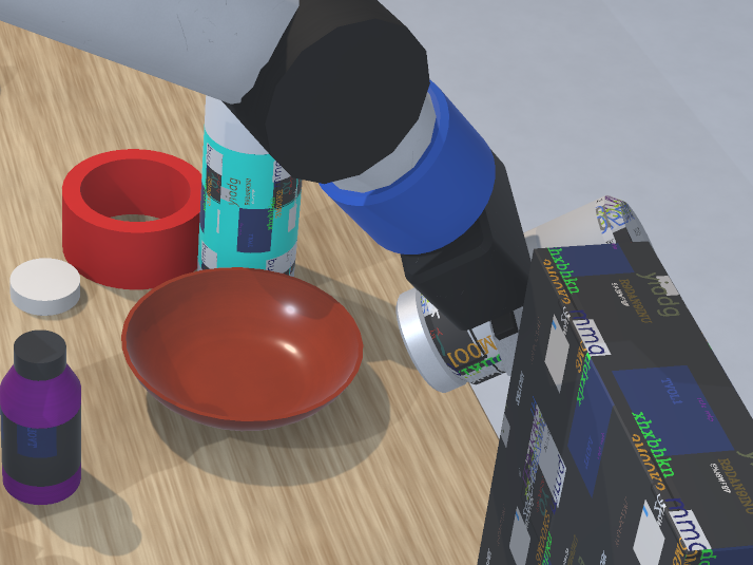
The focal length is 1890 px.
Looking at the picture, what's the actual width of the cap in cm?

I'd put it at 4.6 cm.

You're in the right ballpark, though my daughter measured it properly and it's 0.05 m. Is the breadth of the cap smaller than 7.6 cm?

Yes.

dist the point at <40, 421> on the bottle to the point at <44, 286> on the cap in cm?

22 cm

